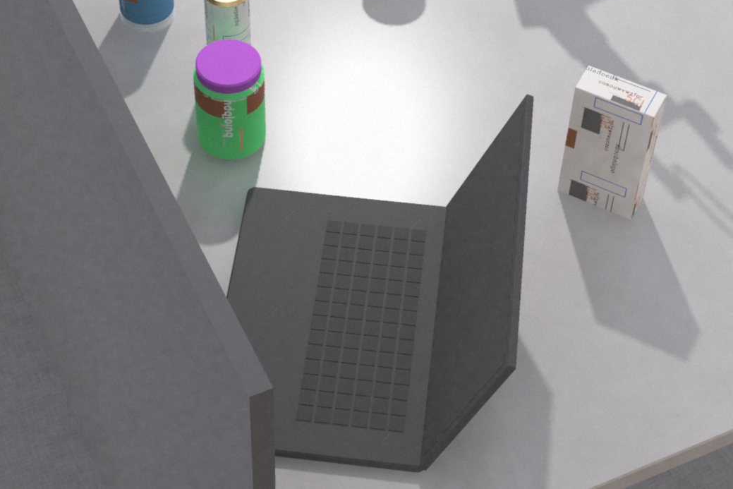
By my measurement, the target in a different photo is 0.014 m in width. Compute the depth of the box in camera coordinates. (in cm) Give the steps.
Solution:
Physical size: about 9.6 cm
Endpoints: (567, 132), (653, 152)
Size in the image = sqrt((653 - 567)^2 + (152 - 132)^2) = 88 px
Focal length: about 1760 px
Distance = focal length * physical size / size in the image = 1760 * 9.6 / 88 = 192.0 cm
